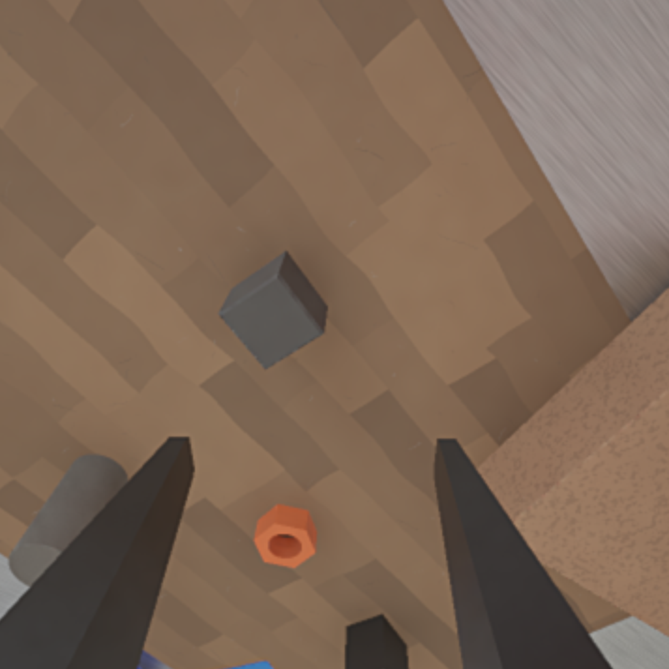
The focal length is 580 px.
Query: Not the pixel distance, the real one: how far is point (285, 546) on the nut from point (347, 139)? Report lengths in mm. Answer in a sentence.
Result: The 3D distance between point (285, 546) on the nut and point (347, 139) comes to 232 millimetres.
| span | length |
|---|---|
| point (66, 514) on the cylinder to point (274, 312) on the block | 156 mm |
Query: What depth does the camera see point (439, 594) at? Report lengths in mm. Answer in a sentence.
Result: Relative to the camera, point (439, 594) sits at a depth of 379 millimetres.
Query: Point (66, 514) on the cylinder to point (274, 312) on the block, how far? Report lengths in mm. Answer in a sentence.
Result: Going straight from point (66, 514) on the cylinder to point (274, 312) on the block covers 156 millimetres.
